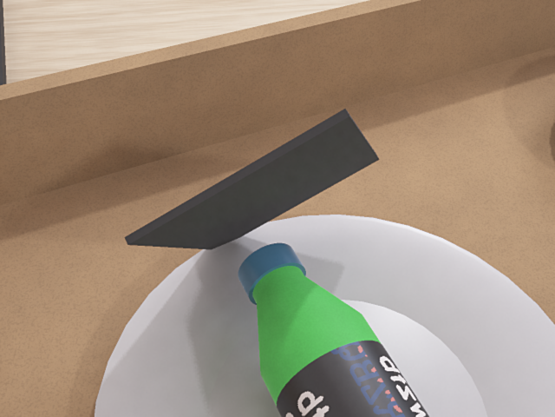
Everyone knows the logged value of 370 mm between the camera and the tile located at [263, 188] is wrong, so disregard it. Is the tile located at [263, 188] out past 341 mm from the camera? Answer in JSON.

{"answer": false}

